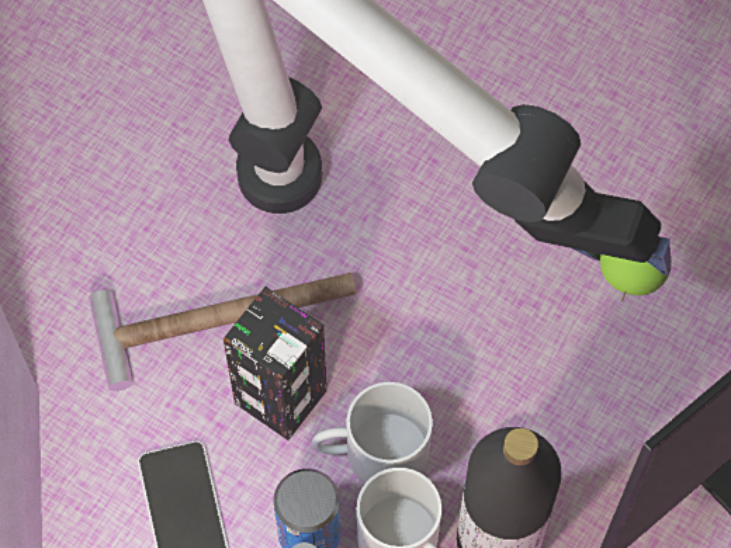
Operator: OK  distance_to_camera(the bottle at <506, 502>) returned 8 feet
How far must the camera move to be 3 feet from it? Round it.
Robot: 5 feet
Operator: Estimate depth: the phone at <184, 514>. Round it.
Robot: approximately 9 feet
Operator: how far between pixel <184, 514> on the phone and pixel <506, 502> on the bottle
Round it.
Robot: approximately 2 feet
